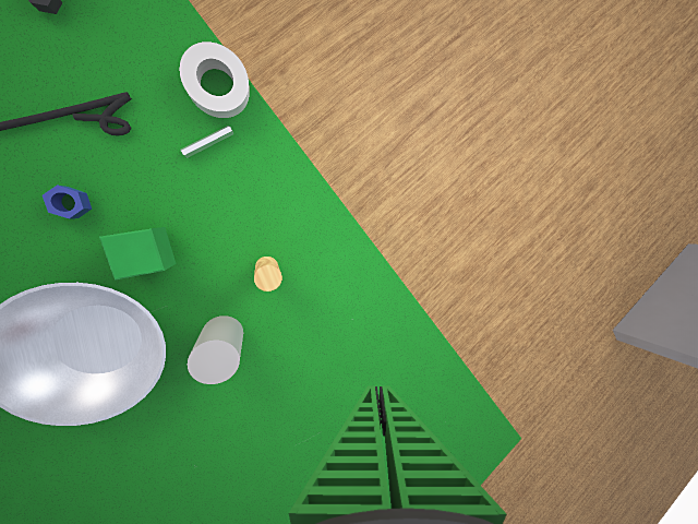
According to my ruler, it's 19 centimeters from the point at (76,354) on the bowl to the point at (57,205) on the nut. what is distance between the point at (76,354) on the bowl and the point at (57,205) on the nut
19 centimeters

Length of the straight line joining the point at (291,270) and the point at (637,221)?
about 301.8 centimeters

